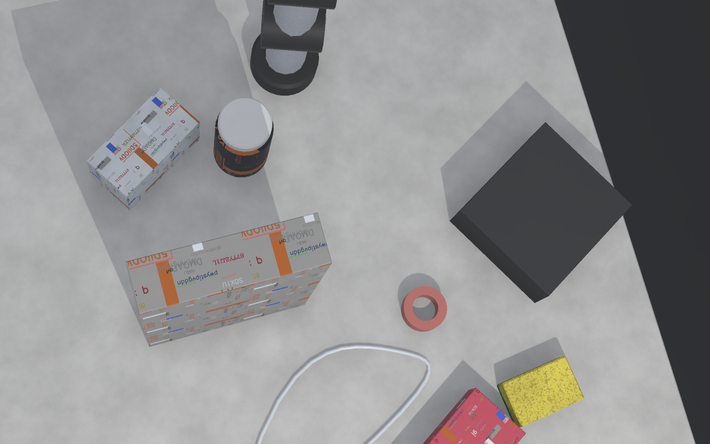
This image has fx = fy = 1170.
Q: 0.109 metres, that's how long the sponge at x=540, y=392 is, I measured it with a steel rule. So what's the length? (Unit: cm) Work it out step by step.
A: True span = 10.9 cm (from the question)
There's nothing to calculate: the length is 10.9 cm.
